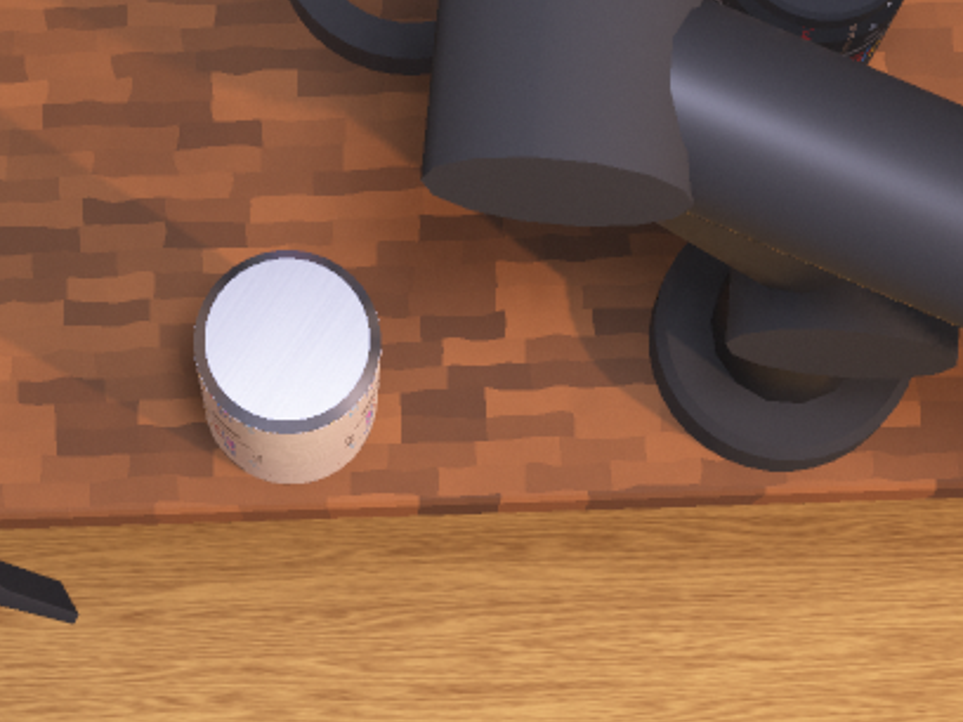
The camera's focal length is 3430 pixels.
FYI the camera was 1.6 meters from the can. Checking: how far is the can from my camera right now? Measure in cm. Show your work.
Distance from the camera = 160.0 cm (given)
No estimate is needed, so the answer is 160.0 cm.
